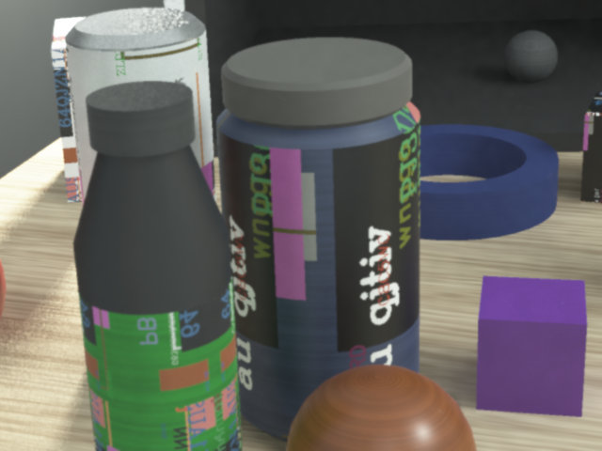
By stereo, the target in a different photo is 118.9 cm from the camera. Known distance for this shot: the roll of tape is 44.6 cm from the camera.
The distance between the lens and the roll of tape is 44.6 cm.
